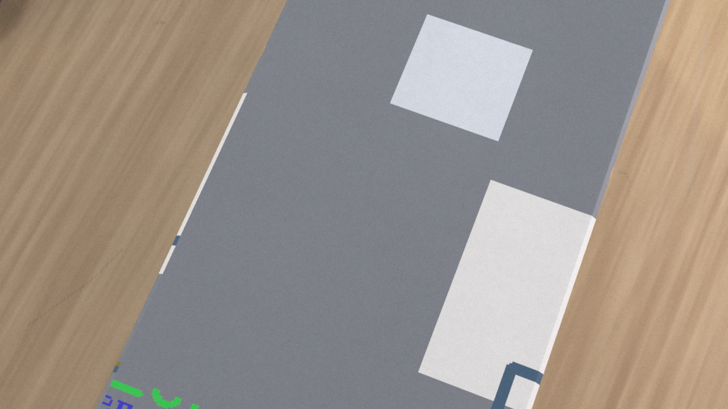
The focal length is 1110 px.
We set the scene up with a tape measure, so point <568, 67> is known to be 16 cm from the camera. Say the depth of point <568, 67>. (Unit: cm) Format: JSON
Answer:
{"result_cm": 16}
